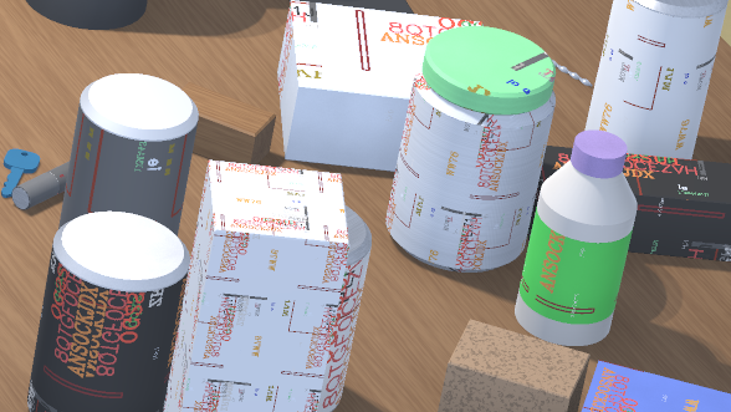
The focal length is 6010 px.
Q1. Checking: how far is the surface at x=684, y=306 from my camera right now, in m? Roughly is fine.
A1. 3.5m

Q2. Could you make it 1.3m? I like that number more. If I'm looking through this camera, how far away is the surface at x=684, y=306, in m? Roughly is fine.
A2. 3.5m

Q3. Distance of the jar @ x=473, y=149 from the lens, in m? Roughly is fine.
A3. 3.4m

